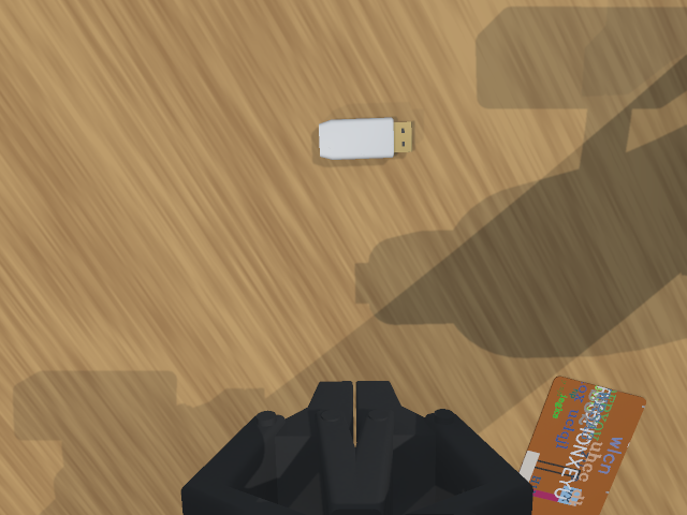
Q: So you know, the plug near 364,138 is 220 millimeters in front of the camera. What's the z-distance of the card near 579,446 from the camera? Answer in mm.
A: The camera is 260 millimeters from the card near 579,446.
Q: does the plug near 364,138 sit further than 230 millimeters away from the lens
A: no
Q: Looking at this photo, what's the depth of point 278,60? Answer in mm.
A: That's 222 millimeters.
